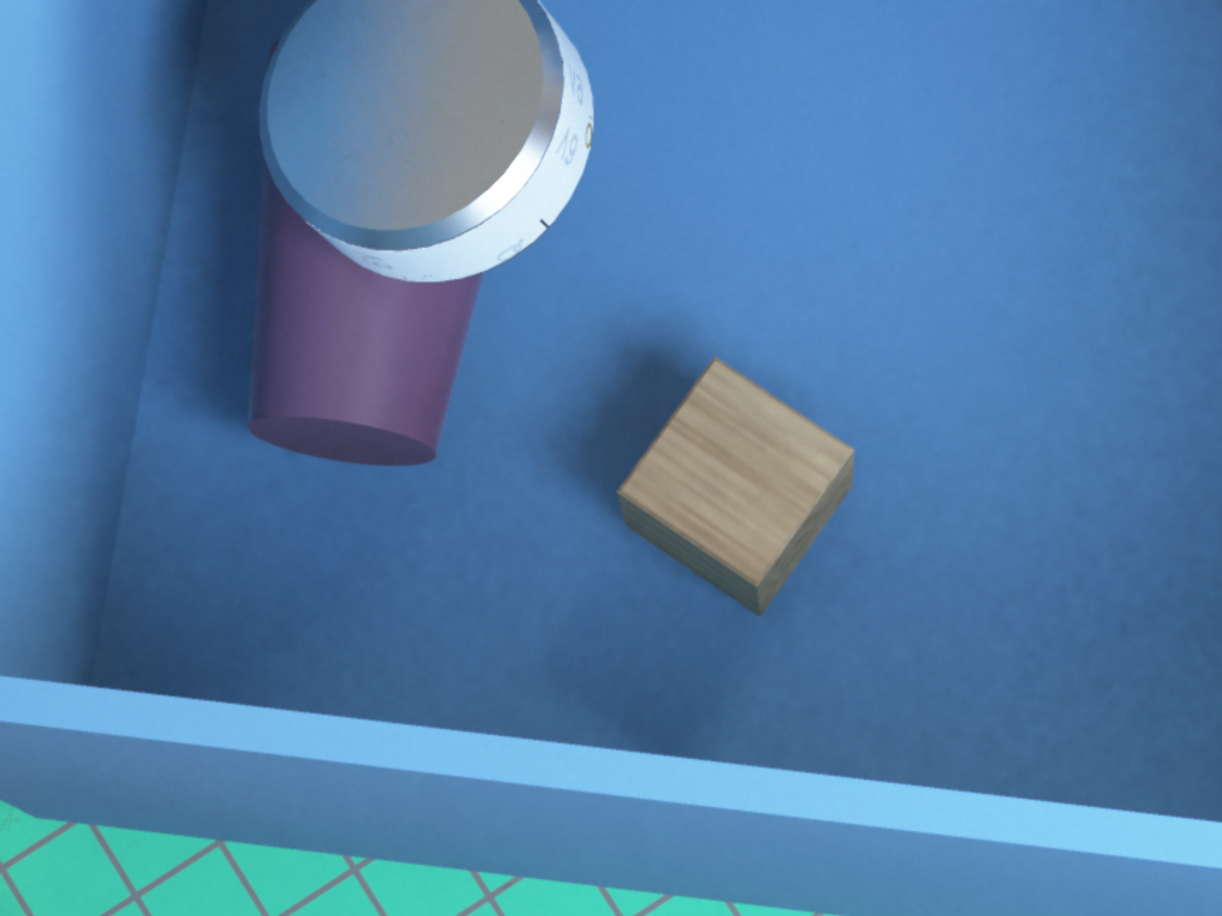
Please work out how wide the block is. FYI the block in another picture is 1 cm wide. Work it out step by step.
Distance ~ 90.8 cm
Endpoints: (660, 433), (814, 539)
Size in the image = sqrt((814 - 660)**2 + (539 - 433)**2) = 187 px
Focal length ~ 3240 px
True size = distance * size in the image / focal length = 90.8 * 187 / 3240 = 5.2 cm
